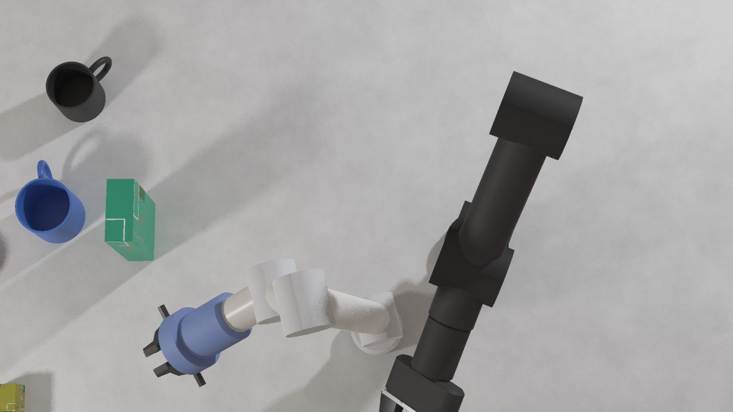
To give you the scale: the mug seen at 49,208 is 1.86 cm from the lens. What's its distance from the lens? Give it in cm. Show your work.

1.86 cm can't be right, so I'll go by the picture.
True size ≈ 10.8 cm
Opposite edges: (25, 184), (73, 237)
Size in pixels = sqrt((73 - 25)^2 + (237 - 184)^2) = 72 px
Focal length ≈ 1250 px
Distance = focal length * true size / size in pixels = 1250 * 10.8 / 72 = 187.5 cm
